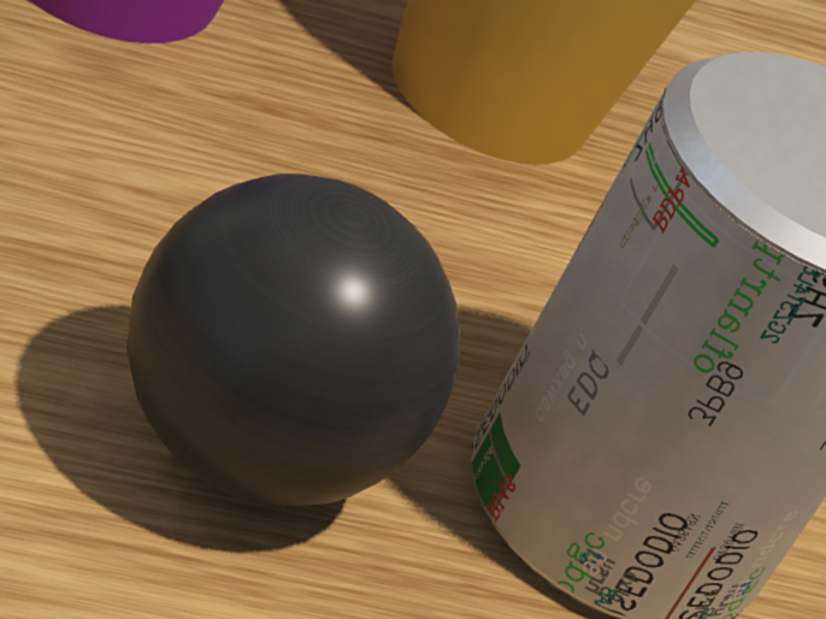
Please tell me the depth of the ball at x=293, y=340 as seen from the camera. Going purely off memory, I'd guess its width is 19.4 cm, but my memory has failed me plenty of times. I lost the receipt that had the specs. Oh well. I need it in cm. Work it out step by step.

Physical size ~ 6.8 cm
Endpoints: (175, 457), (409, 223)
Size in pixels = sqrt((409 - 175)**2 + (457 - 223)**2) = 331 px
Focal length ~ 2570 px
Depth = focal length * physical size / size in pixels = 2570 * 6.8 / 331 = 52.8 cm
